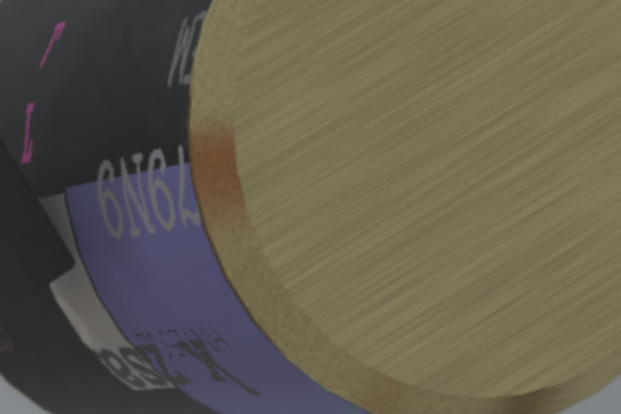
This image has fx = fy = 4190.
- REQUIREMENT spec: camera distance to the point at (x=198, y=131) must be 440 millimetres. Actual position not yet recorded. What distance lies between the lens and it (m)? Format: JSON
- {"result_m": 0.507}
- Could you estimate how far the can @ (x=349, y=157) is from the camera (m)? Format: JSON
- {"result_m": 0.511}
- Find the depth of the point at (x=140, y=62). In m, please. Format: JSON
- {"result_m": 0.526}
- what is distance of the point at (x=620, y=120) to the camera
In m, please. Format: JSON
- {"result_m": 0.527}
